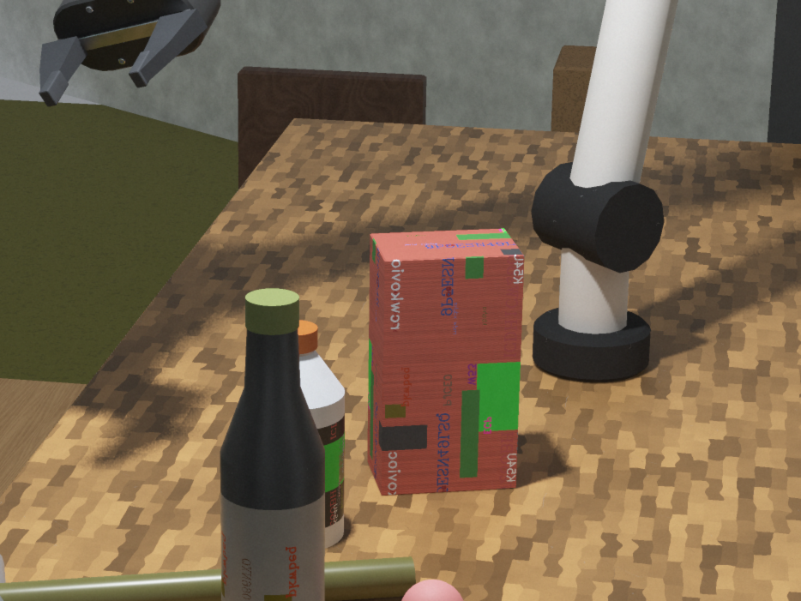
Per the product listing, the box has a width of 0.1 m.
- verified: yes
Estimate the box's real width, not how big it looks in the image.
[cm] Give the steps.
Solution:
Real size ≈ 10.0 cm, as given
No estimate is needed, so the answer is 10.0 cm.
